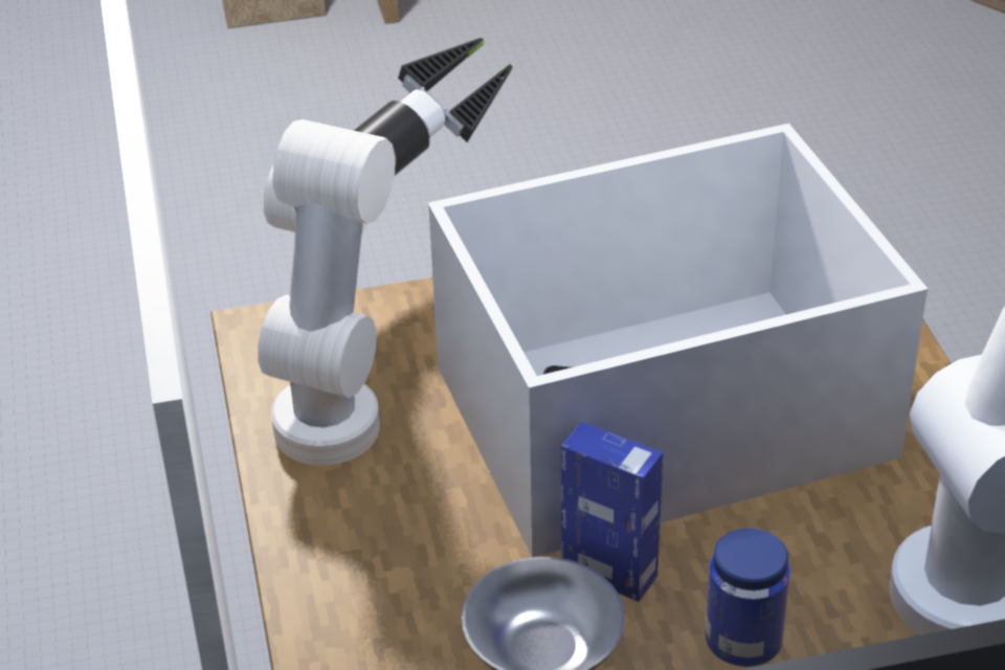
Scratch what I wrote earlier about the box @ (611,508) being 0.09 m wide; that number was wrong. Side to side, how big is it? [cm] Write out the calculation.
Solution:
Distance: about 177.8 cm
Endpoints: (562, 509), (660, 514)
Size in pixels = sqrt((660 - 562)^2 + (514 - 509)^2) = 98 px
Focal length: about 1920 px
True size = distance * size in pixels / focal length = 177.8 * 98 / 1920 = 9.1 cm
